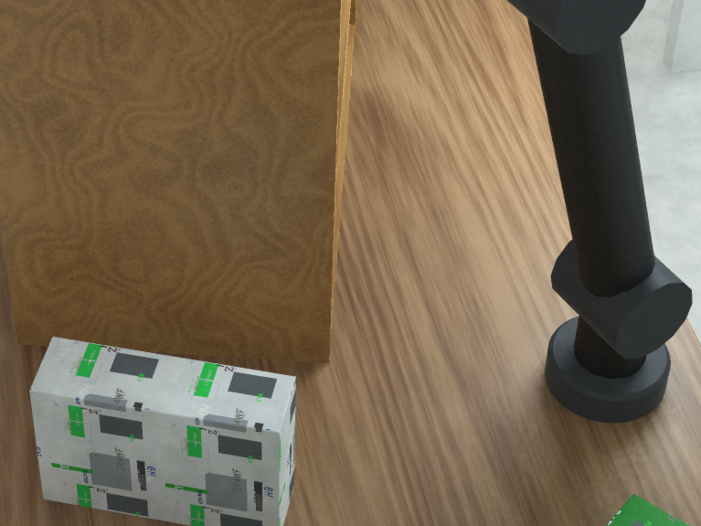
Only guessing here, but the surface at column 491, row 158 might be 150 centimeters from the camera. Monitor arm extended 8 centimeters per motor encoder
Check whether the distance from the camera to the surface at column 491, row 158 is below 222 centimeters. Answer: Yep.
